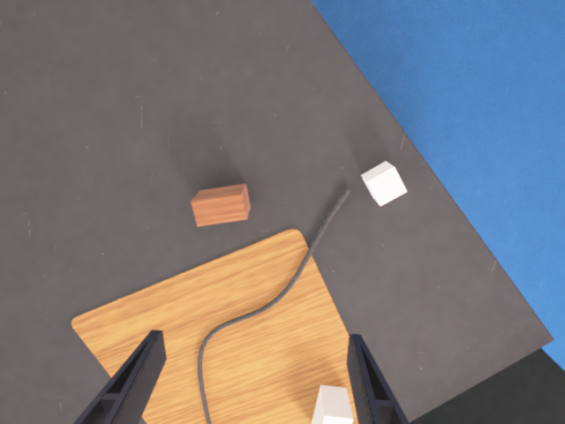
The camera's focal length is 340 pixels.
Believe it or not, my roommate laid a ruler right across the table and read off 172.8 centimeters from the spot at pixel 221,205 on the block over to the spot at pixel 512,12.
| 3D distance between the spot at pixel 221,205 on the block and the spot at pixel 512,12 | 172.8 centimeters |
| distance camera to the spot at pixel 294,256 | 58.4 centimeters |
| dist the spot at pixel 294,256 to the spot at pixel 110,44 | 42.1 centimeters |
